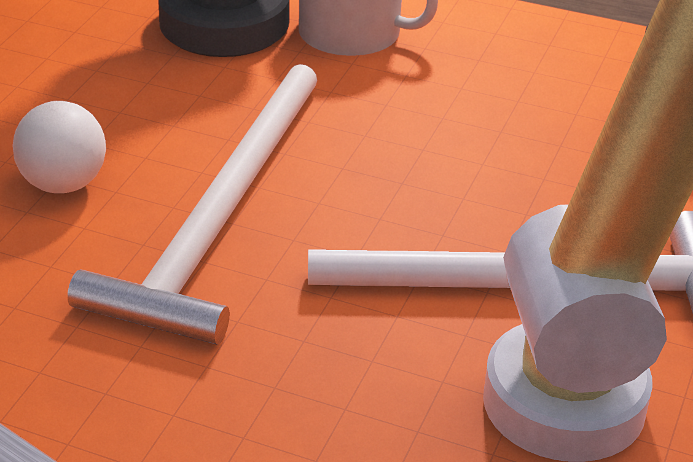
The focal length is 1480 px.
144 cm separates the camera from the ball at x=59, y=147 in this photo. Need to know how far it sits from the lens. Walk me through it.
Depth = 144.0 cm (from the question)
So the depth is 144.0 cm.
